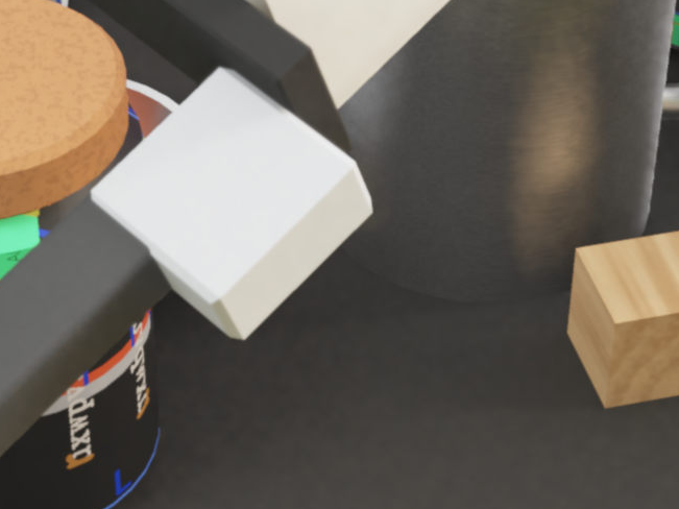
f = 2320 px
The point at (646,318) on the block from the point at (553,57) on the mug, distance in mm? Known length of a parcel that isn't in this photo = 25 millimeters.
~66 millimeters
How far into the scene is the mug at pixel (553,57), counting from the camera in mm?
~552 millimeters
